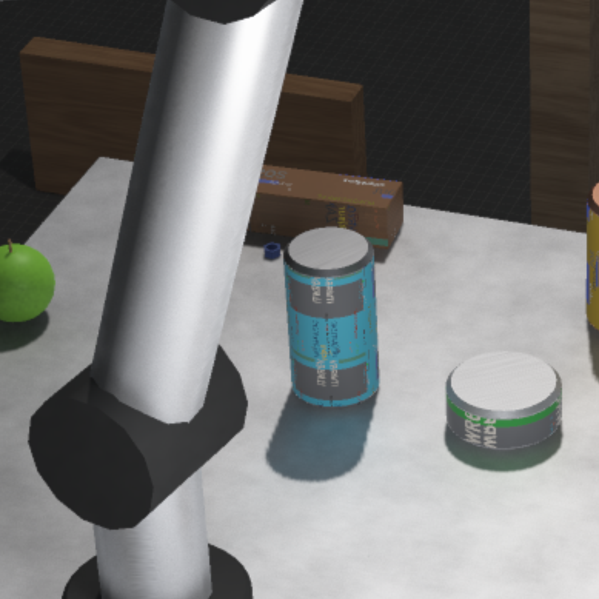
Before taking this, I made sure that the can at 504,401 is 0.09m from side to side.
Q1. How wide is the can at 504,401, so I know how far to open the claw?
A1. 0.09m.

